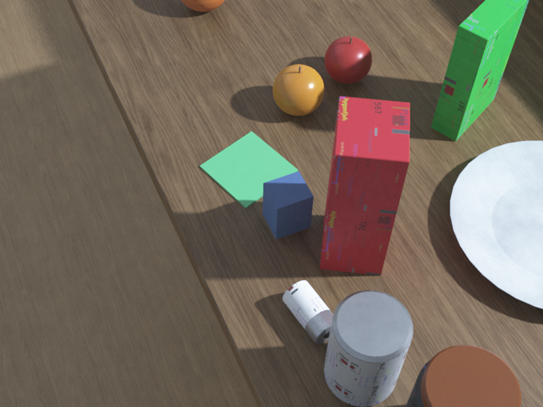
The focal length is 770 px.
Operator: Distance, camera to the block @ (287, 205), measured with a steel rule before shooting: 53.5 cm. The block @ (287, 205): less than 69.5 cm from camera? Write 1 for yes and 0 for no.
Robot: 1
